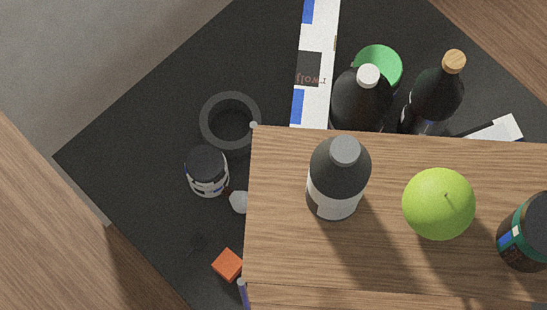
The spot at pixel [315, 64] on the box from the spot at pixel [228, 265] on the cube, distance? 0.347 m
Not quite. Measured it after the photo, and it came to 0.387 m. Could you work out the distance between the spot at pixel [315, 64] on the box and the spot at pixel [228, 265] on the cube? 0.387 m
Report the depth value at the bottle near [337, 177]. 0.957 m
